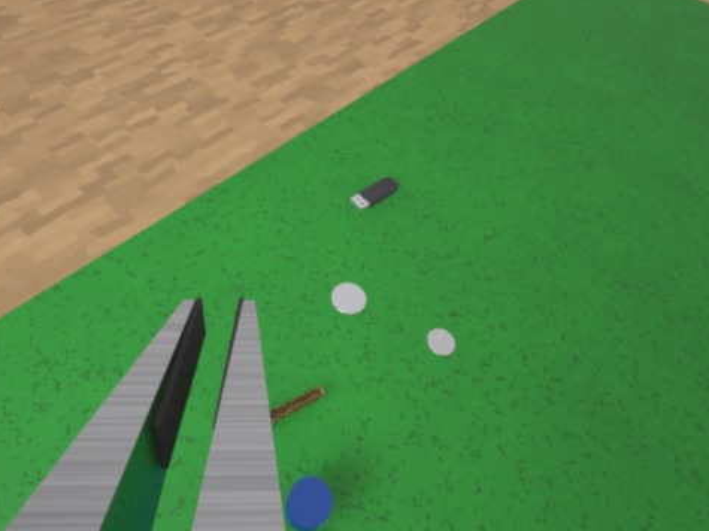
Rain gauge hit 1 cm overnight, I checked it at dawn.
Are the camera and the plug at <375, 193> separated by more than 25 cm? yes
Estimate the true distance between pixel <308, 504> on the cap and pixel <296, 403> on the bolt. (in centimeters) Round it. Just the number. 6
